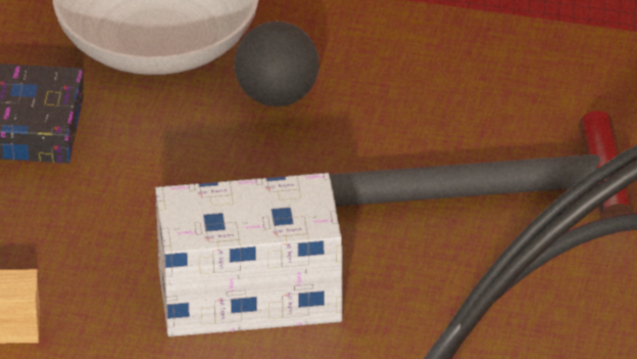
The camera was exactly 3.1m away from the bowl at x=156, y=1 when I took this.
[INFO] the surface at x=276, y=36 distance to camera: 3m
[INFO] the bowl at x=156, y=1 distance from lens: 3.1m
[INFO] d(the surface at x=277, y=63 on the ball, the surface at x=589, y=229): 0.4m
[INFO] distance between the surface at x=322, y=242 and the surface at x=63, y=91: 0.3m
